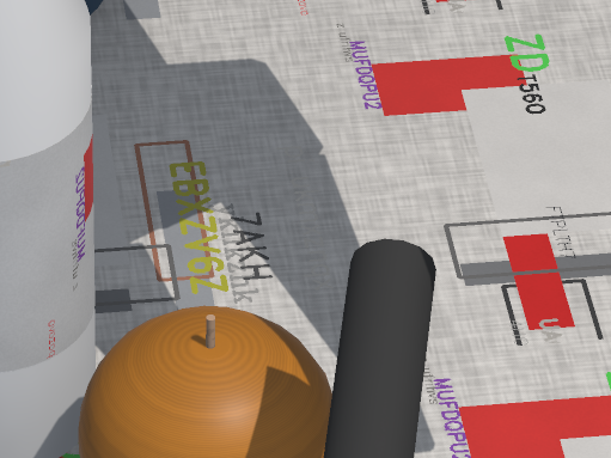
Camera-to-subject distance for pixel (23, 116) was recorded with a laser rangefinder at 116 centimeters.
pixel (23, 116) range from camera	116 centimeters
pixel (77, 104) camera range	118 centimeters
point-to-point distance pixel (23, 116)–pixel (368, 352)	15 centimeters
